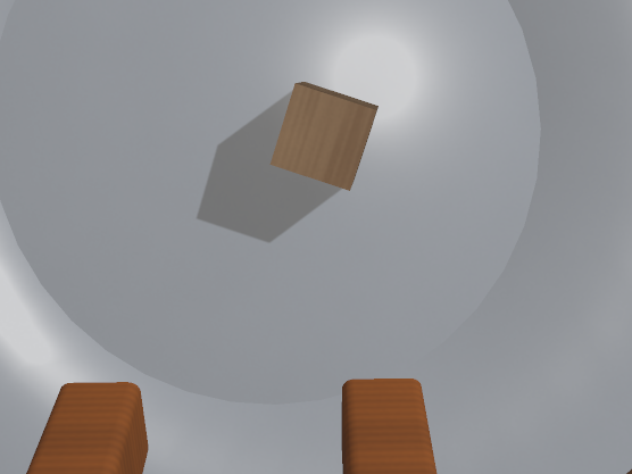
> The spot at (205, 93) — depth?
Around 19cm.
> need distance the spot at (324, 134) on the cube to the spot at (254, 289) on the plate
Looks like 5cm.
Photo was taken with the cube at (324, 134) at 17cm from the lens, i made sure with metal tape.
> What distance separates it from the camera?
Depth: 17cm.
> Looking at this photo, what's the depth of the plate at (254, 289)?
20cm from the camera.
